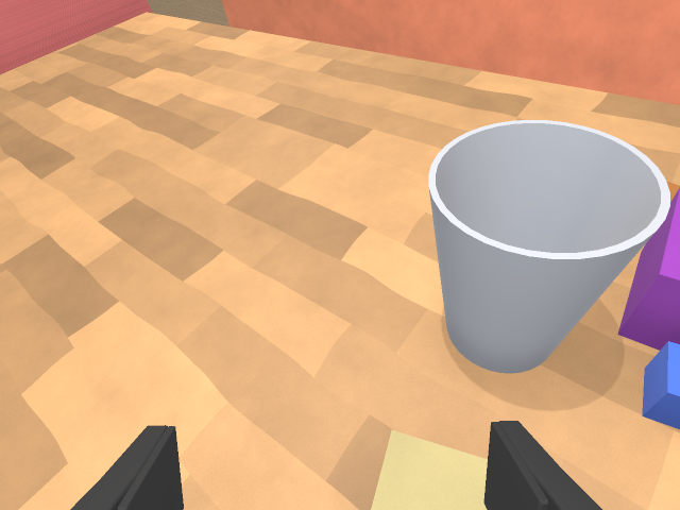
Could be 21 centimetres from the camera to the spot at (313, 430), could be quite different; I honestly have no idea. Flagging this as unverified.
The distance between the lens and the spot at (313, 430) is 22.8 centimetres.
